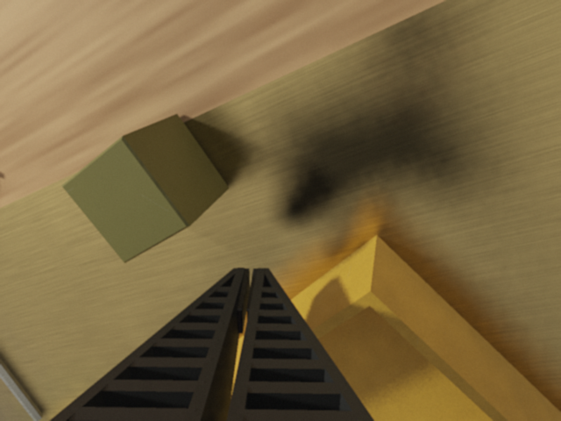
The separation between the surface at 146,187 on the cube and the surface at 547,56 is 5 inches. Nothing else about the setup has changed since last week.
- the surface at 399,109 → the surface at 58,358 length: 9.9 inches
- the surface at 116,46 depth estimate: 5.8 inches
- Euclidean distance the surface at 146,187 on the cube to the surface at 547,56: 5 inches
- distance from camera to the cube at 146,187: 5 inches
